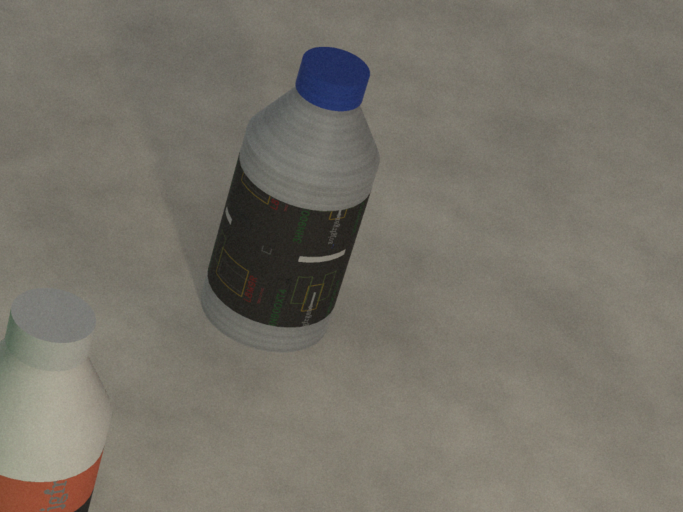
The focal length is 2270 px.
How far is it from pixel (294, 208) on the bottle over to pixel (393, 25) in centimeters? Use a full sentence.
The straight-line distance between pixel (294, 208) on the bottle and pixel (393, 25) is 33.3cm.

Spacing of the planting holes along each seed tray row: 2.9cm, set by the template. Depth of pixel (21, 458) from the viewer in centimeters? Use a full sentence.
The camera depth at pixel (21, 458) is 79.5cm.

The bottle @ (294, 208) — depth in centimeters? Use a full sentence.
The range from the camera to the bottle @ (294, 208) is 97.9cm.

